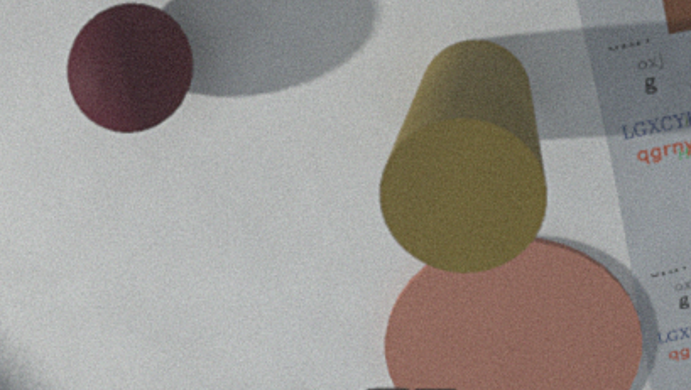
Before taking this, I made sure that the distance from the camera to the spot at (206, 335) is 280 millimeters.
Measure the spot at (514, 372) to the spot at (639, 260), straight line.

I get 64 millimeters.

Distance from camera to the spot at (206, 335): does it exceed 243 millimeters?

yes

